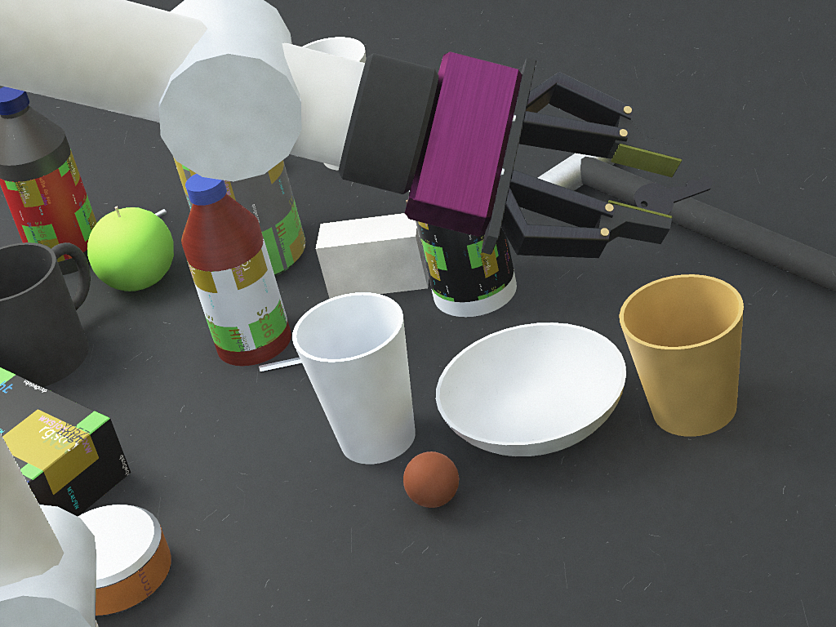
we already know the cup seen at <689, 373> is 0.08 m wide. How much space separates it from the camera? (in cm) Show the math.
True span ≈ 8.0 cm, as given
Endpoints: (630, 351), (740, 358)
Apparent span = √((740 − 630)² + (358 − 351)²) = 110 px
Focal length ≈ 1840 px
Depth = focal length × true span ÷ apparent span = 1840 × 8.0 ÷ 110 = 133.8 cm
